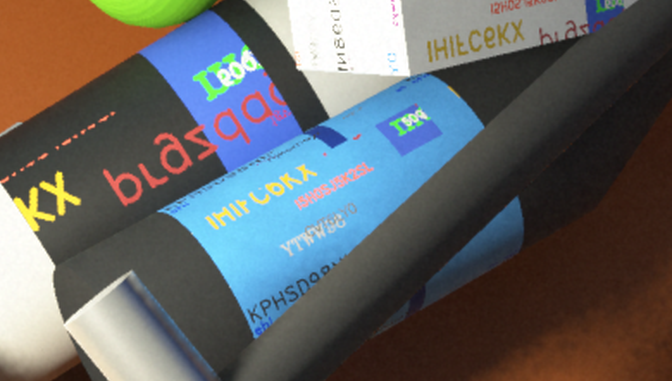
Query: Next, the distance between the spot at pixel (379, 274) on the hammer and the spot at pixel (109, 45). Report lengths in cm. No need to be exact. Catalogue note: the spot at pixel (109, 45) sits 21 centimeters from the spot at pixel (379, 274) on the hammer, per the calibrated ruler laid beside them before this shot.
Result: 21 centimeters
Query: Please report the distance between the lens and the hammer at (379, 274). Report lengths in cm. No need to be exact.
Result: roughly 70 centimeters
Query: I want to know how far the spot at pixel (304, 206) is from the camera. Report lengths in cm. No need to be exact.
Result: roughly 74 centimeters
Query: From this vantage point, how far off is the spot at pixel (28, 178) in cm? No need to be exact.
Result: roughly 79 centimeters
